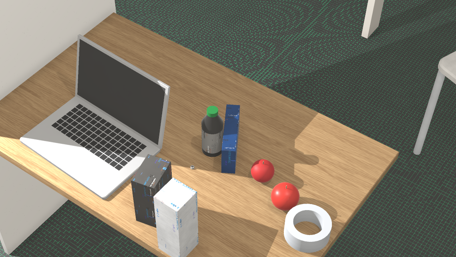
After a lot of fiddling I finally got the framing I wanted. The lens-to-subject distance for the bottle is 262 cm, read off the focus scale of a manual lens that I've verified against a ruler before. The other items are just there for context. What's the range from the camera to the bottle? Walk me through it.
Distance ≈ 262.0 cm (from the question)
So the depth is 262.0 cm.
